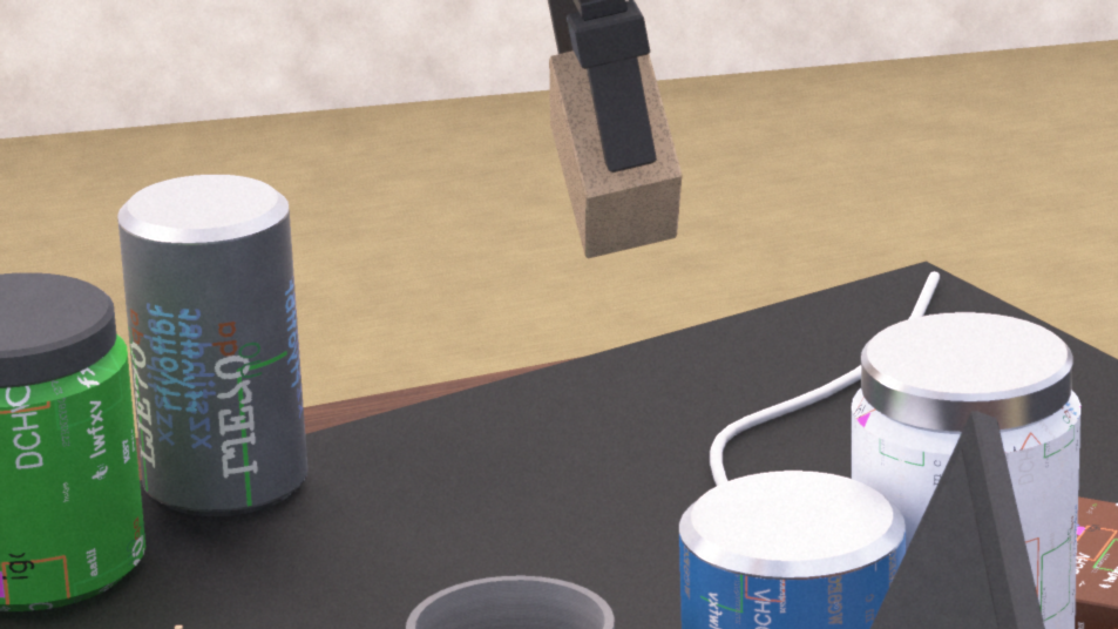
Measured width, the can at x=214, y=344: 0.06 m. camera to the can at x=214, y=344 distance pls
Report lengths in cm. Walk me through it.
Real size = 6.0 cm (from the question)
Endpoints: (131, 353), (297, 337)
Size in the image = sqrt((297 - 131)**2 + (353 - 337)**2) = 167 px
Focal length ~ 3690 px
Depth = focal length * real size / size in the image = 3690 * 6.0 / 167 = 132.6 cm
